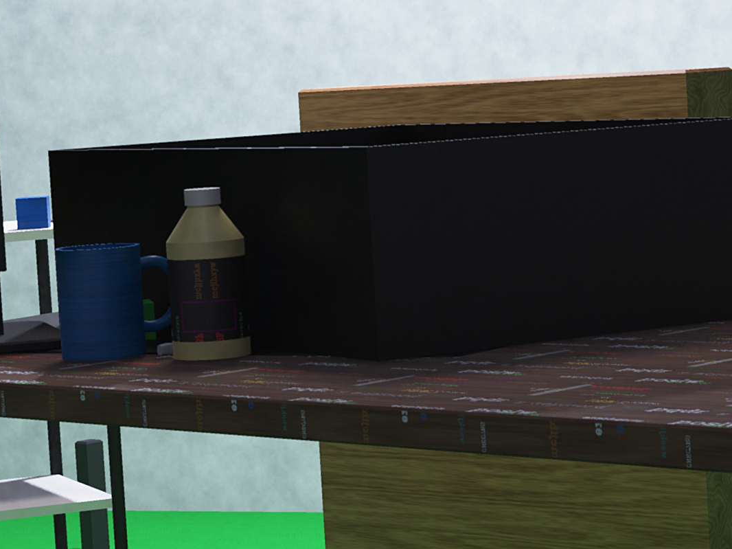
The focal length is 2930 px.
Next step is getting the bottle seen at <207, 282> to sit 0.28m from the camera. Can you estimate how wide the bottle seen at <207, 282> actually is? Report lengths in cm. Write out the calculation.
Depth ~ 242.6 cm
Opposite edges: (168, 276), (246, 271)
Apparent size = sqrt((246 - 168)**2 + (276 - 271)**2) = 78 px
True size = depth * apparent size / focal length = 242.6 * 78 / 2930 = 6.5 cm
